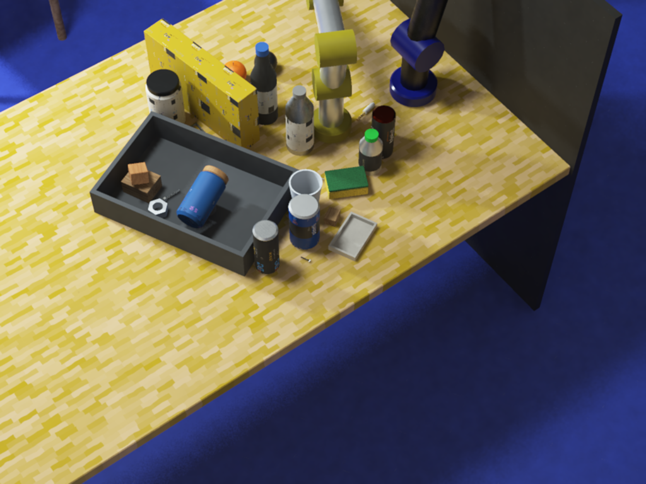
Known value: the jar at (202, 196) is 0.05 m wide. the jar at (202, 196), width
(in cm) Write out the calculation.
Physical span ≈ 5.0 cm (as stated)
So the width is 5.0 cm.
